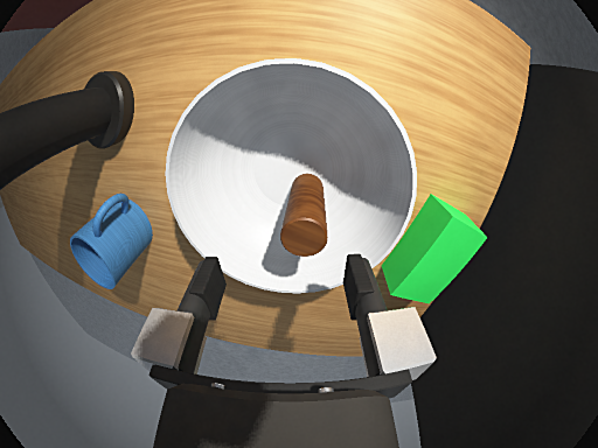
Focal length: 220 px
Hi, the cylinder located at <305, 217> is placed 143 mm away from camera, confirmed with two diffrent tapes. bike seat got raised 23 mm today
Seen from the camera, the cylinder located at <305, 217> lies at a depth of 143 mm.
